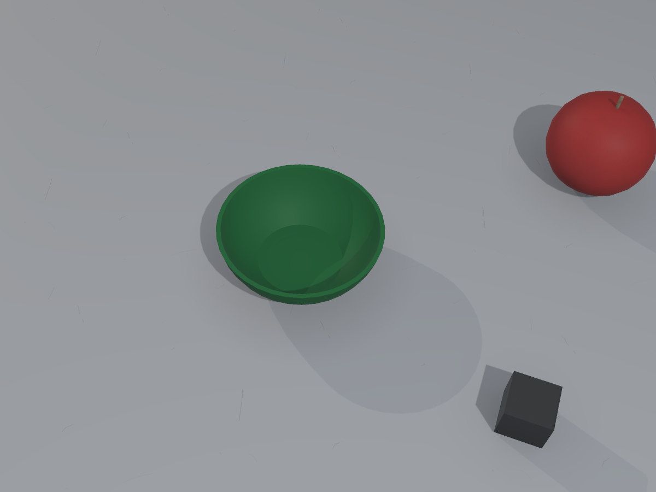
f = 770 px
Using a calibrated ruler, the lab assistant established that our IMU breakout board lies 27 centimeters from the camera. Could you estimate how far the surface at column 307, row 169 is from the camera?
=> 54.1 centimeters
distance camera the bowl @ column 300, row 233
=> 55 centimeters
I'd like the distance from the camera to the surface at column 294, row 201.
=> 55.3 centimeters
